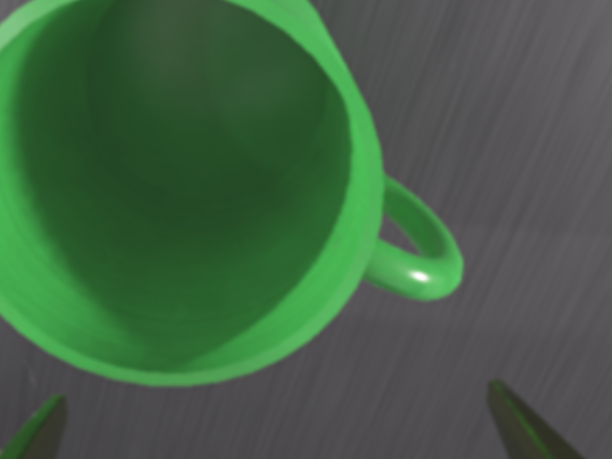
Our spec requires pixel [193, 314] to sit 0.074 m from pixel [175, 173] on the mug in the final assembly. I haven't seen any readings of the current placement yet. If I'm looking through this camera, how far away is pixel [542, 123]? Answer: 0.241 m
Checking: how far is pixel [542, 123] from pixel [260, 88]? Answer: 0.097 m
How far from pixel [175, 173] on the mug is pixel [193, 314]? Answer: 0.079 m
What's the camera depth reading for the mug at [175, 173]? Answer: 0.238 m
